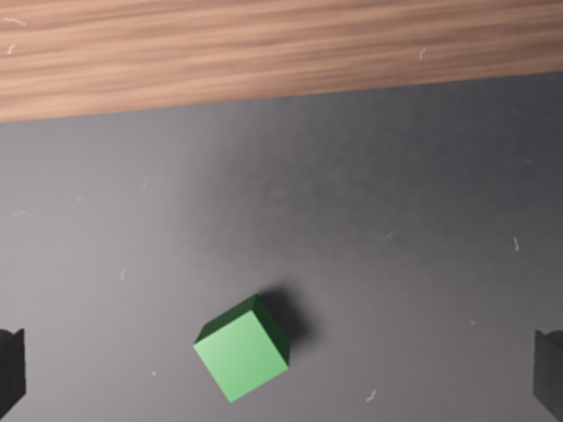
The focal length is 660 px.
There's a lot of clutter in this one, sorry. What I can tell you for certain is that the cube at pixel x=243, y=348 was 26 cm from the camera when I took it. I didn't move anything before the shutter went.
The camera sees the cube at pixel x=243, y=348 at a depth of 26 cm.
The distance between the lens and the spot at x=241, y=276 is 28 cm.
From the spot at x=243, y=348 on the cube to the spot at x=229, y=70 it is 11 cm.
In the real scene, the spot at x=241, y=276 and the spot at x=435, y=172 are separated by 9 cm, point to point.
